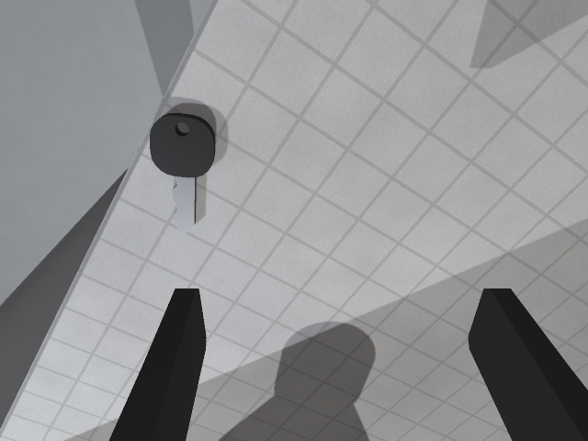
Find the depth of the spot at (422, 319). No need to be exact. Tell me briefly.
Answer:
About 0.16 m from the camera.
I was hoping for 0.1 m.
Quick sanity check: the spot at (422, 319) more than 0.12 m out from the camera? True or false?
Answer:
True
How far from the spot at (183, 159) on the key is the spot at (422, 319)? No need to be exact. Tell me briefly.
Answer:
Straight line: 0.11 m.
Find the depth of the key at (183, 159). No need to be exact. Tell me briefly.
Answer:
Close to 0.12 m.
